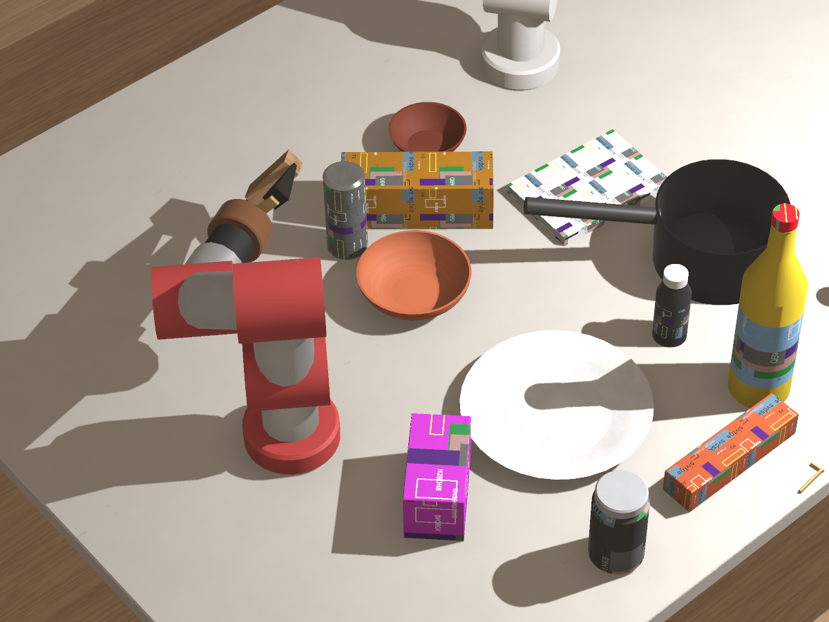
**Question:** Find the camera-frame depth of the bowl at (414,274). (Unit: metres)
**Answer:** 2.84 meters

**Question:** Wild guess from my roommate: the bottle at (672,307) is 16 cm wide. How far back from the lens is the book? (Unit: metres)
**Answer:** 2.93 meters

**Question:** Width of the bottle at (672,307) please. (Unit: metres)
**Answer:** 0.04 meters

